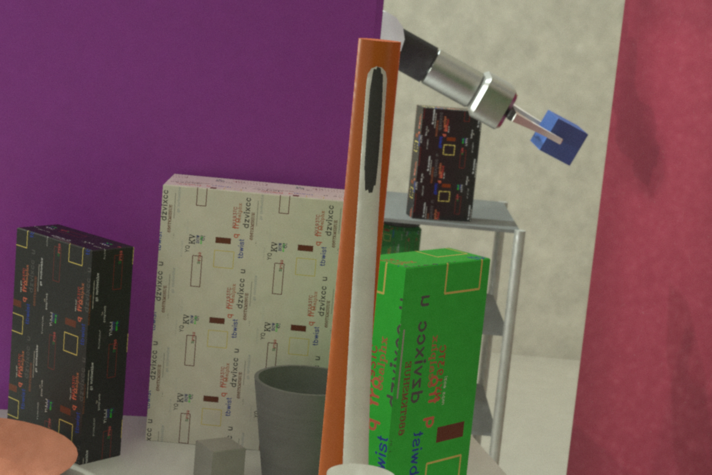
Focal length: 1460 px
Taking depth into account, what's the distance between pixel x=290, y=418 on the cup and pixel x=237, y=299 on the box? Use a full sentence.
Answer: The 3D distance between pixel x=290, y=418 on the cup and pixel x=237, y=299 on the box comes to 4.7 inches.
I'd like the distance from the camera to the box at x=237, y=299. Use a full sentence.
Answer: Along the camera's viewing axis, the box at x=237, y=299 is 43.8 inches out.
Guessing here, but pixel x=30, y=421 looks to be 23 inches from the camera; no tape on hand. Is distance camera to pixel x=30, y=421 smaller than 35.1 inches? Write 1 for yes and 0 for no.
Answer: 0
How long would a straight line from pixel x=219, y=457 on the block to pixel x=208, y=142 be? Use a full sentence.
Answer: Taking depth into account, pixel x=219, y=457 on the block and pixel x=208, y=142 are 10.2 inches apart.
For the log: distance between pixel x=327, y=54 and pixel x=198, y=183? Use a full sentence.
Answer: The vector from pixel x=327, y=54 to pixel x=198, y=183 has a length of 5.8 inches.
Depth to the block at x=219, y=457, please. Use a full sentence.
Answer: Seen from the camera, the block at x=219, y=457 lies at a depth of 41.1 inches.
